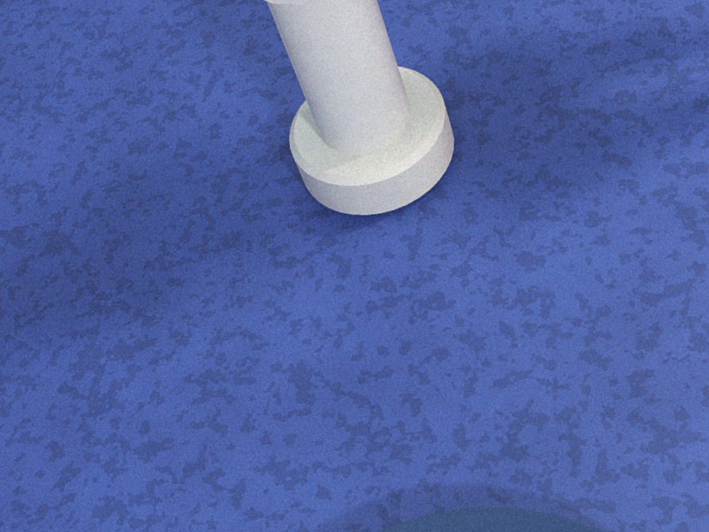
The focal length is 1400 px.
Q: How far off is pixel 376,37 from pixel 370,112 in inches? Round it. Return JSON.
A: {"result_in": 2}
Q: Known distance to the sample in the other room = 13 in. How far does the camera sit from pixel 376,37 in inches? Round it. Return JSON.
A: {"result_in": 30}
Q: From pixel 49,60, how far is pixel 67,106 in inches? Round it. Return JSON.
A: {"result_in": 2}
